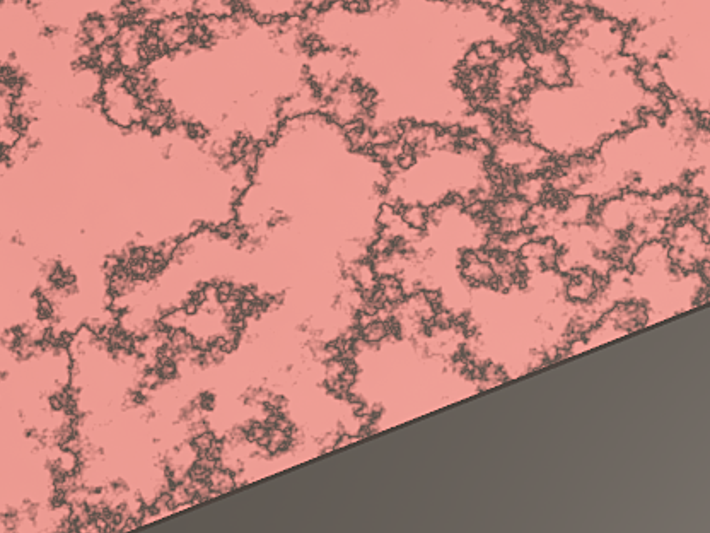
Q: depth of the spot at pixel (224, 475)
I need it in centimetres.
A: ~215.3 centimetres.
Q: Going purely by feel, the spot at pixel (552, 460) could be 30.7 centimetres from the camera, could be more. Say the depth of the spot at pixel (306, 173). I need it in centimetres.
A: ~220.2 centimetres.
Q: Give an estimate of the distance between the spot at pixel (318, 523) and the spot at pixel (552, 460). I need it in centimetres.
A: ~5.9 centimetres.
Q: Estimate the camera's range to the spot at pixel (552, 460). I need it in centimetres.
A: ~120 centimetres.
